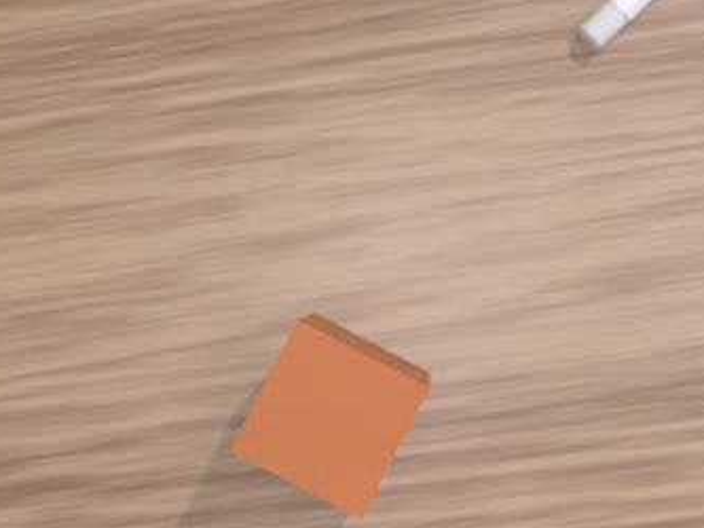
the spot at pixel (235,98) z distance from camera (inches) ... 12.9
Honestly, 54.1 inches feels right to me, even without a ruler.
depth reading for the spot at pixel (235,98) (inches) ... 12.9
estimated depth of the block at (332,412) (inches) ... 11.3
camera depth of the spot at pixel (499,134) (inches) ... 12.7
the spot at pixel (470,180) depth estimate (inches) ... 12.7
